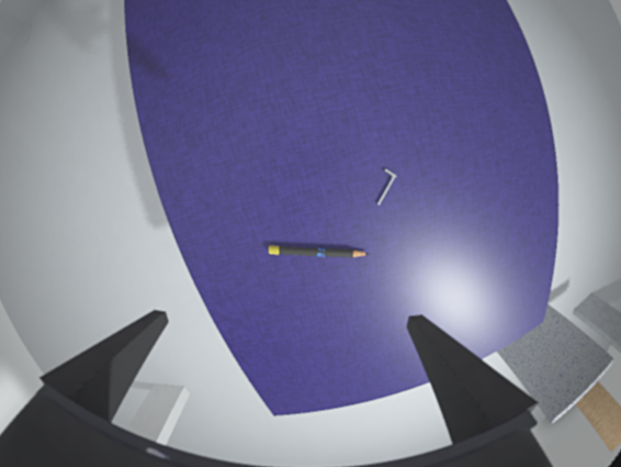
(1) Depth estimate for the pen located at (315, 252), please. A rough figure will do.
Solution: 29 centimetres
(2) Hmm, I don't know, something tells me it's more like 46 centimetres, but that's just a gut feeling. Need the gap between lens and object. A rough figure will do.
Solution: 29 centimetres
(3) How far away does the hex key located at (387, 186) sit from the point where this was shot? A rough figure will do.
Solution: 27 centimetres
